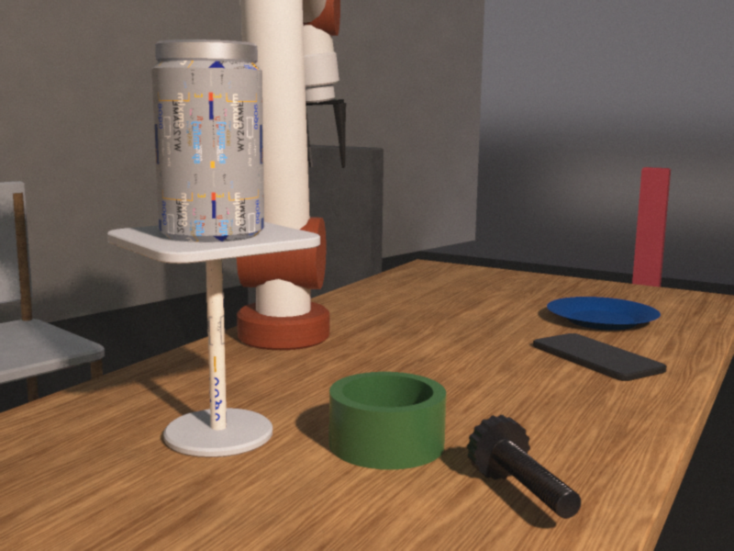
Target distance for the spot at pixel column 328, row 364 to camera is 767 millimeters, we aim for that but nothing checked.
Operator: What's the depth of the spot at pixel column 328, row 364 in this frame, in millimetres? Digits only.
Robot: 901
